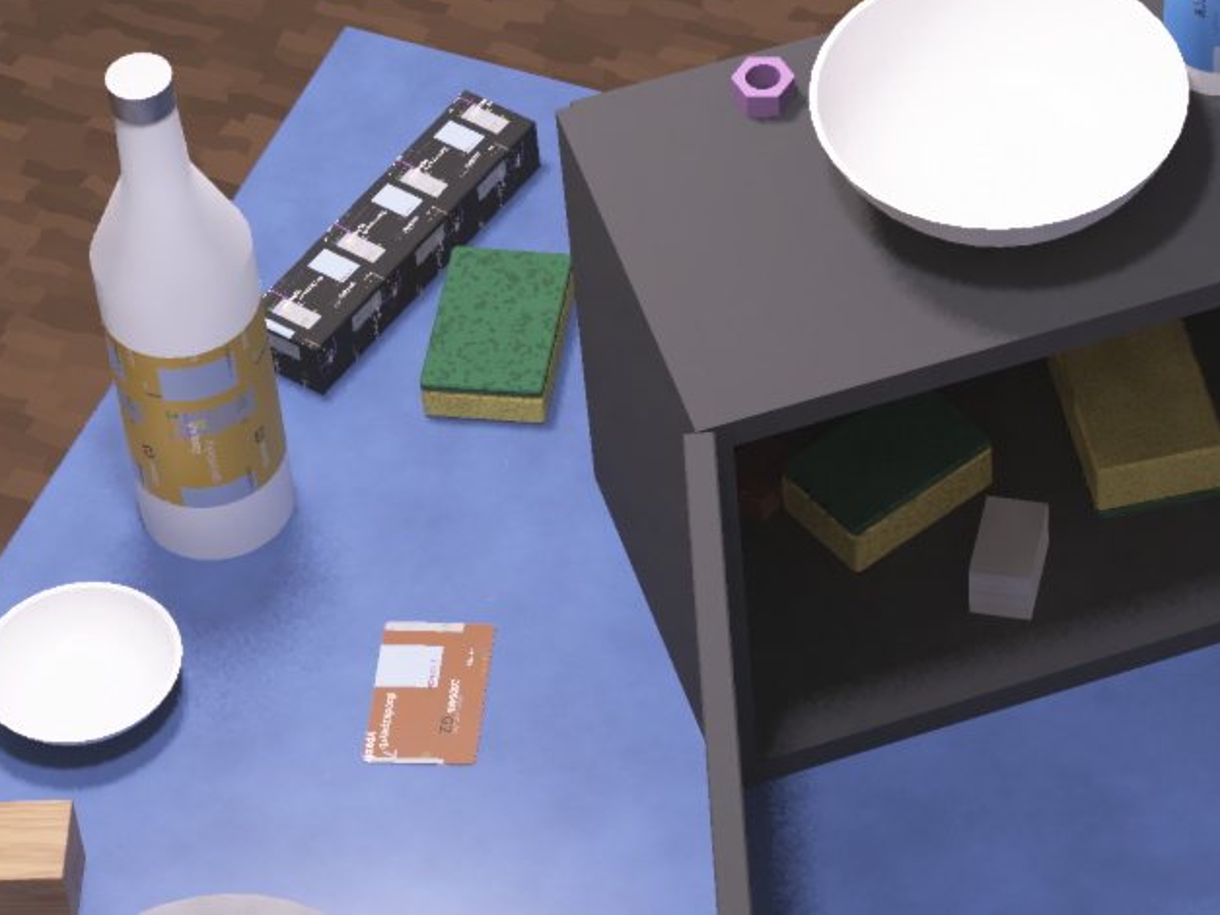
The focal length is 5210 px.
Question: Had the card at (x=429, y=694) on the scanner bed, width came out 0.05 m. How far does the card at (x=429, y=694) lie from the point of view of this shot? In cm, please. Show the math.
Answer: Actual size = 5.0 cm (your figure)
Edges: (375, 685), (483, 701)
Size in the image = √((483 - 375)² + (701 - 685)²) = 109 px
Distance from the camera = focal length × actual size / size in the image = 5210 × 5.0 / 109 = 239.0 cm
